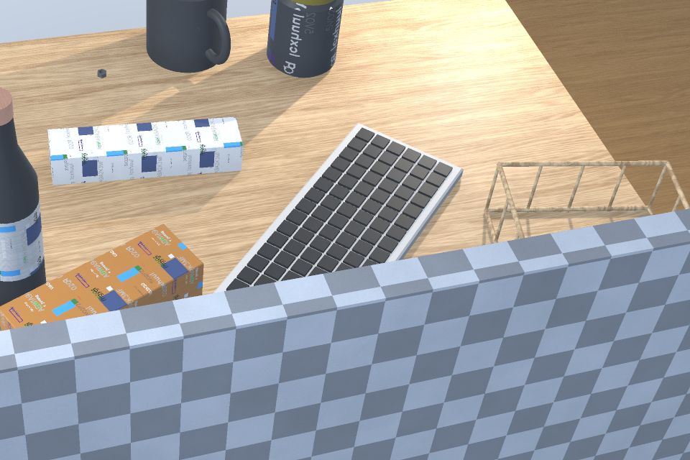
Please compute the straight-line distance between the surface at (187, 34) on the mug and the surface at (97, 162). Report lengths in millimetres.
206
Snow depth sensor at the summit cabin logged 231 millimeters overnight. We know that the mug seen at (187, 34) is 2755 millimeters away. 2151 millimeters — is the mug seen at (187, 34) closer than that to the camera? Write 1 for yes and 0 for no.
0
